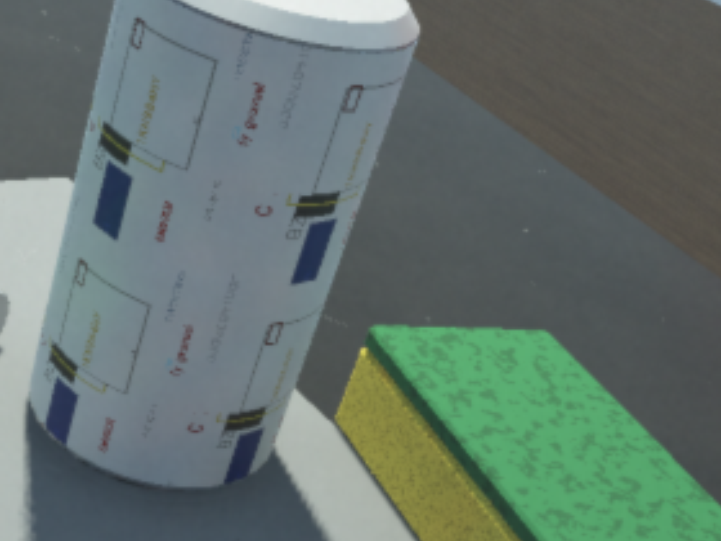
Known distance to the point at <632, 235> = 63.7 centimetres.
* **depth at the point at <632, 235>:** 63.7 centimetres
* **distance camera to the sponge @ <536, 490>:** 34.5 centimetres
